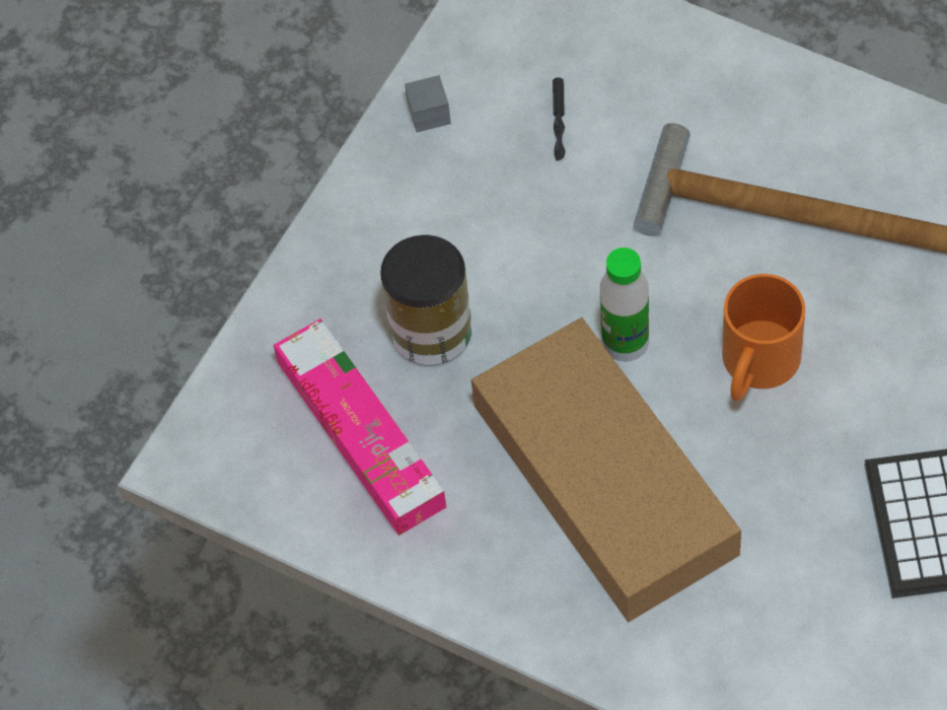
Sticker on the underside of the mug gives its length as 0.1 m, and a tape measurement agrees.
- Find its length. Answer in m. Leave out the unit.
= 0.1
